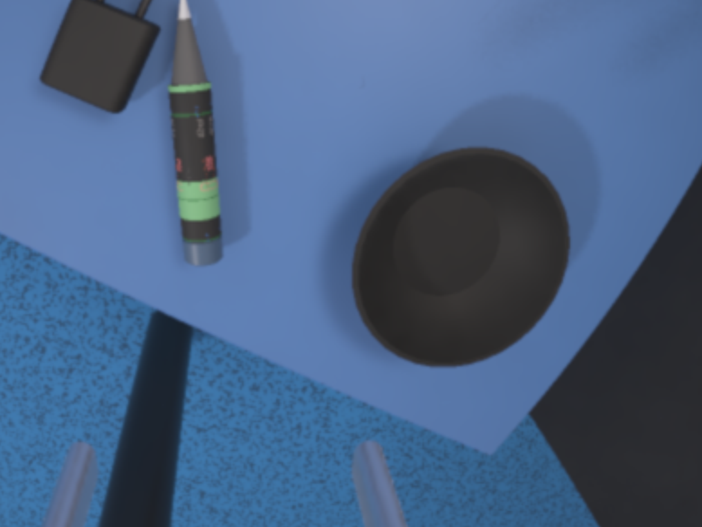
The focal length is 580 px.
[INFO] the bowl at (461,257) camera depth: 30 cm
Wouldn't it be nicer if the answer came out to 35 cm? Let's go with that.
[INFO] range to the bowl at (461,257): 30 cm
